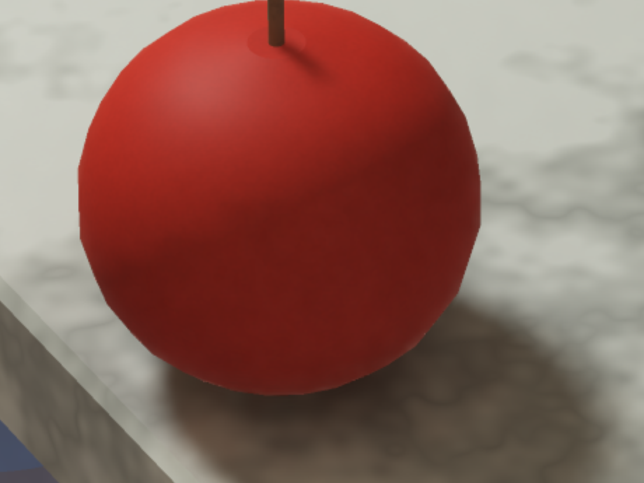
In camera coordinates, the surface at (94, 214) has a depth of 0.722 m.
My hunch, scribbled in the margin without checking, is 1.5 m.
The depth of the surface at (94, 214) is 0.722 m.
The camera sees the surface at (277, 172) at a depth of 0.705 m.
